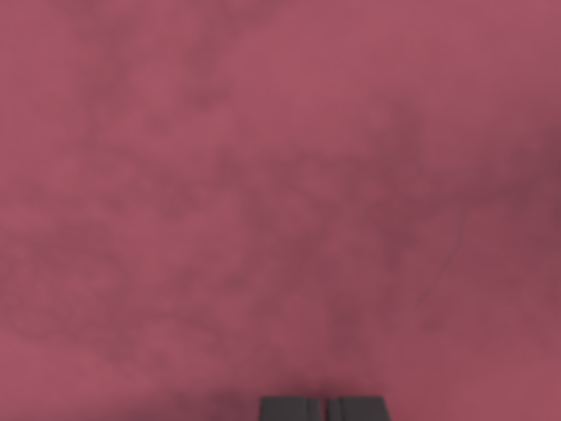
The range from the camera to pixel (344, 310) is 0.11 metres.
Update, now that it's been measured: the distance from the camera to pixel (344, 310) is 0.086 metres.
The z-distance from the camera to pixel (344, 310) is 0.086 metres.
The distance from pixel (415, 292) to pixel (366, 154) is 0.019 metres.
